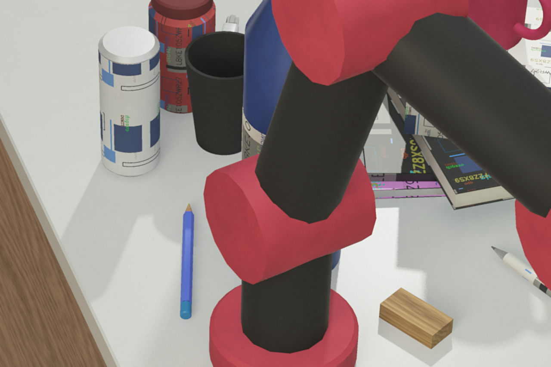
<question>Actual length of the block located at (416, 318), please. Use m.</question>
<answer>0.06 meters</answer>
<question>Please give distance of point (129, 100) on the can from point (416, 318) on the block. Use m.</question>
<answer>0.32 meters</answer>
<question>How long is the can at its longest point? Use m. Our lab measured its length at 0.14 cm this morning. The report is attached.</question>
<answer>That 0.14 cm doesn't fit this picture. I'd estimate 0.14 meters.</answer>
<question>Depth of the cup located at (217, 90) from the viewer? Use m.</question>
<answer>1.94 meters</answer>
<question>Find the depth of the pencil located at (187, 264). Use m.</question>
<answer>1.87 meters</answer>
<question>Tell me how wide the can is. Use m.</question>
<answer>0.05 meters</answer>
